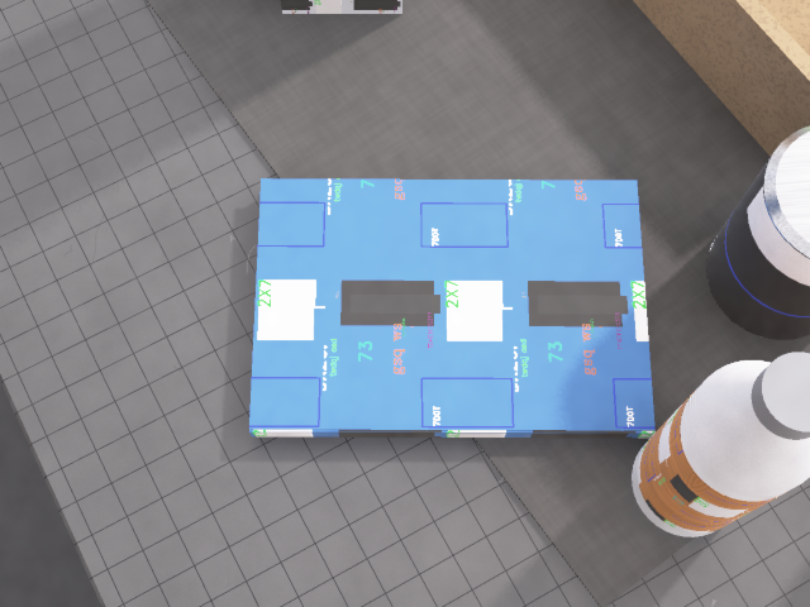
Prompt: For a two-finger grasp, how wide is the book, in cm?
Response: roughly 14.1 centimeters

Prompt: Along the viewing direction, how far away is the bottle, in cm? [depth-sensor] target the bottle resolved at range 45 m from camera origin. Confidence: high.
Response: That 45 m doesn't fit this picture. I'd estimate 44.8 centimeters.

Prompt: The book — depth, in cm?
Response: roughly 59.7 centimeters

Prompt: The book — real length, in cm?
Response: roughly 20.4 centimeters

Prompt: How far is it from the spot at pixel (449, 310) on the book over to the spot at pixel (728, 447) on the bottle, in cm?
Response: roughly 18.9 centimeters

